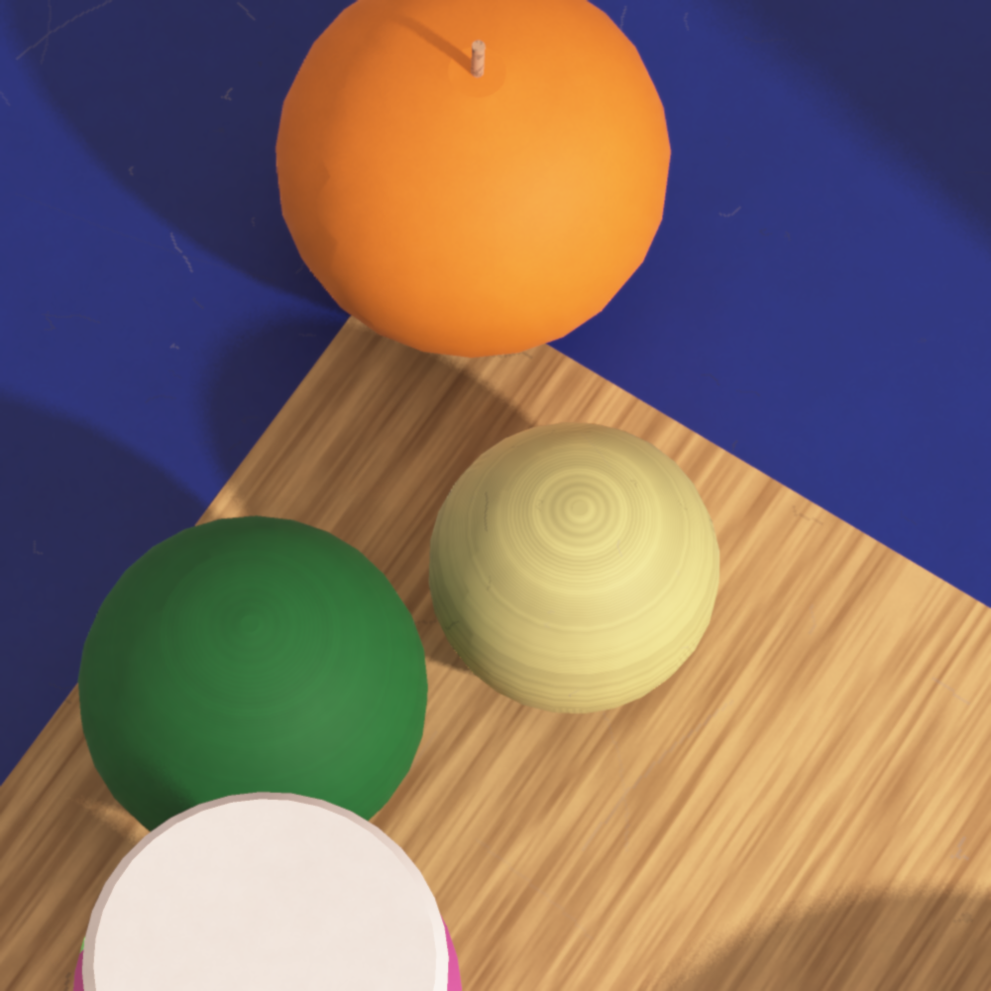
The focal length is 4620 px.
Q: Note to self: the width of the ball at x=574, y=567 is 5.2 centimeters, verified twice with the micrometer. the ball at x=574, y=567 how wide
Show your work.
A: True size = 5.2 cm (as stated)
No estimate is needed, so the answer is 5.2 cm.
